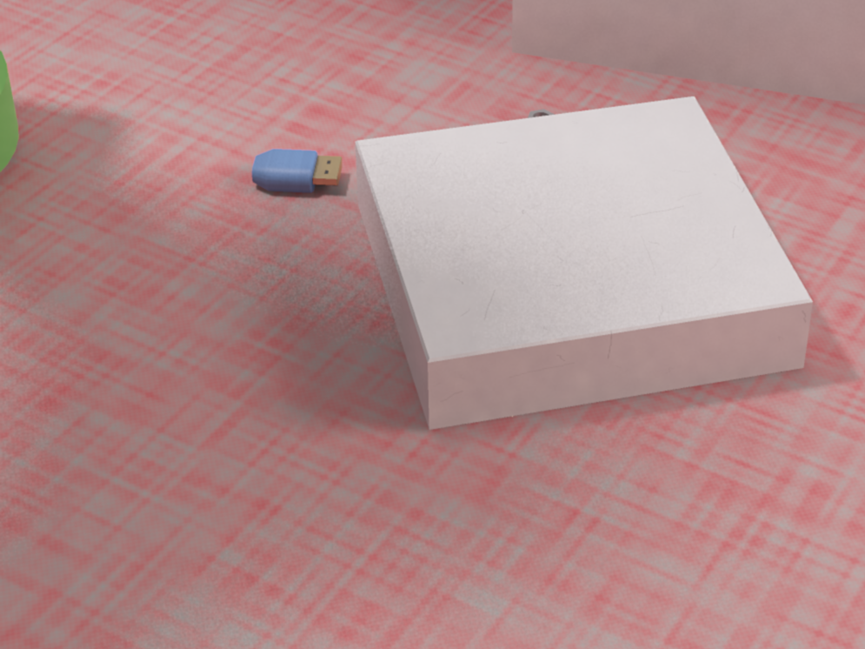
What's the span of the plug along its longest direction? Somewhere around 31 millimeters.
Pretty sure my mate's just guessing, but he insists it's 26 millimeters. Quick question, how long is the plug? About 31 millimeters, I think.
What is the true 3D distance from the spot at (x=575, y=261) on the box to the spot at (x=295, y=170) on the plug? They're about 126 millimeters apart.
